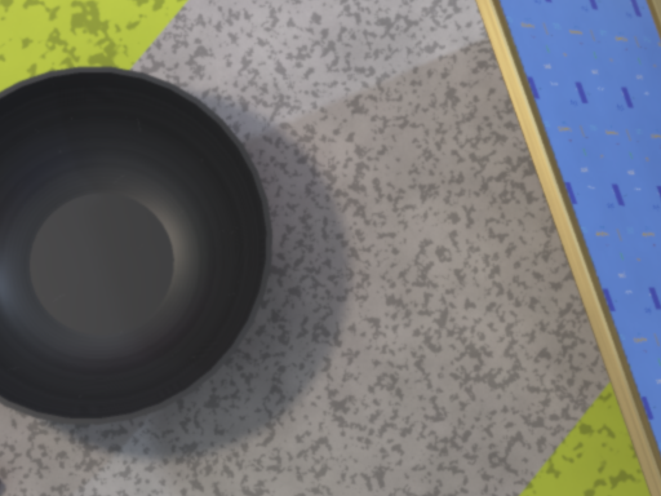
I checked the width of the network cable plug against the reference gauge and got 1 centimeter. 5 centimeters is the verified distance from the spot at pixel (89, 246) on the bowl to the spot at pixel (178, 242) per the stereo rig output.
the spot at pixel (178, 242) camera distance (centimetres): 178
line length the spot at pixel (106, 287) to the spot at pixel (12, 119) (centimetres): 11
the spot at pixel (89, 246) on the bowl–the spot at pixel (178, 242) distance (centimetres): 5
